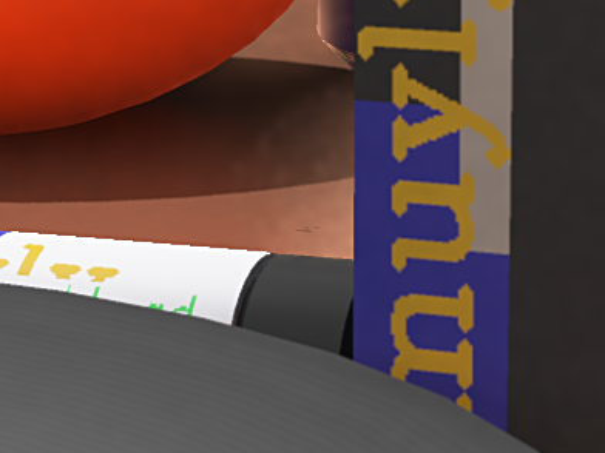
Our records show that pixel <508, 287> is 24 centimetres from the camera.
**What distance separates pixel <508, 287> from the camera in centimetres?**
24 cm

